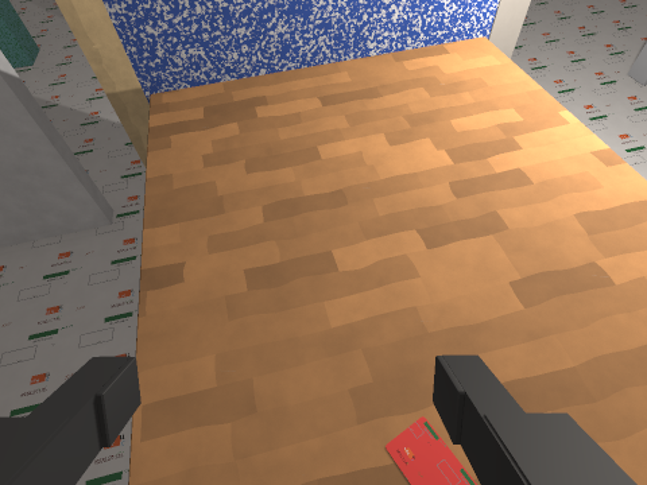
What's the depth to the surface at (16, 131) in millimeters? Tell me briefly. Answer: The surface at (16, 131) sits 1088 millimetres from the camera.
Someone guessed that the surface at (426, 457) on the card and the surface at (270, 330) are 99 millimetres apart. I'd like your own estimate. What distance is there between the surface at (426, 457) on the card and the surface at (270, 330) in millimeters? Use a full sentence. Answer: As the crow flies, the surface at (426, 457) on the card to the surface at (270, 330) is 224 millimetres.
